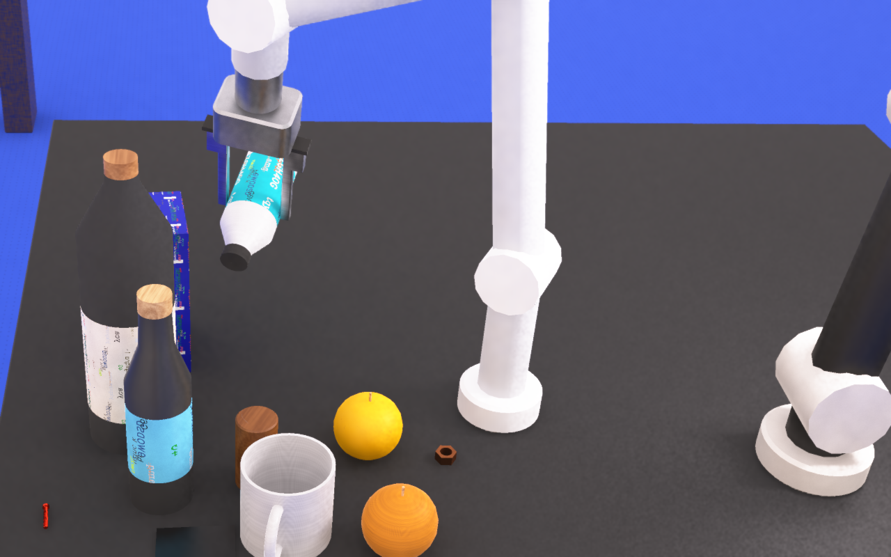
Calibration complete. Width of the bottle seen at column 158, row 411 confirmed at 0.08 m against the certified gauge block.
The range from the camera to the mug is 1.49 m.
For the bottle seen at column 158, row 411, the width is 0.08 m.
